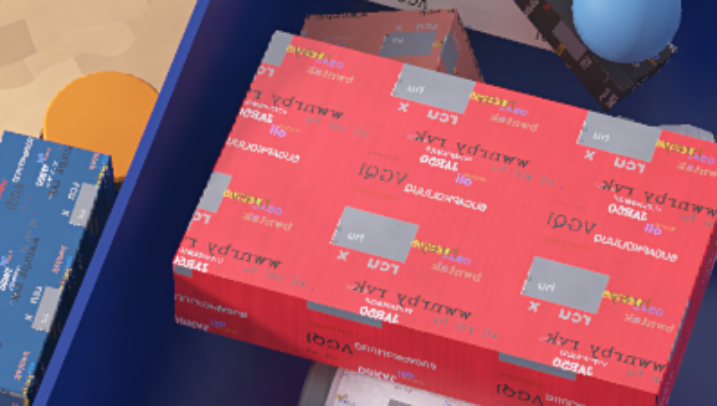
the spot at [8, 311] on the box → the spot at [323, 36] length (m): 0.34
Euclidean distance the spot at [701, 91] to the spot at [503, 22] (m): 0.14
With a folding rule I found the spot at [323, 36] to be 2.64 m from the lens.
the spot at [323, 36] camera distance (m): 2.64
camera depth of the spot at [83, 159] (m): 2.42
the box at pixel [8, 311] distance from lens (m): 2.37
